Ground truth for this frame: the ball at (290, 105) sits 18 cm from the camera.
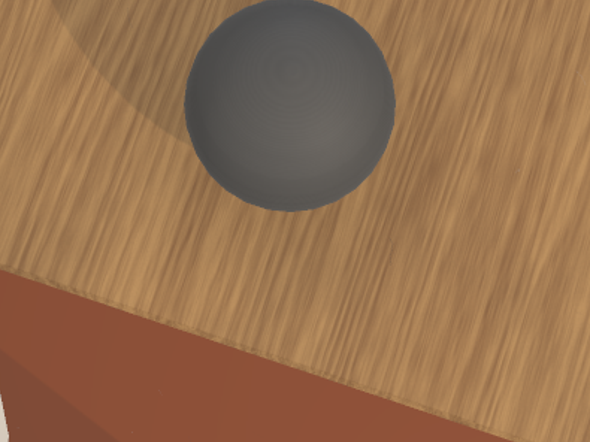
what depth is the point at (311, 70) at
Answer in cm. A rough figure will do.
about 18 cm
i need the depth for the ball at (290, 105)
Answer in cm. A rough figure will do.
18 cm
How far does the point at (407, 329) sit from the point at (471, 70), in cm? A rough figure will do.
about 7 cm
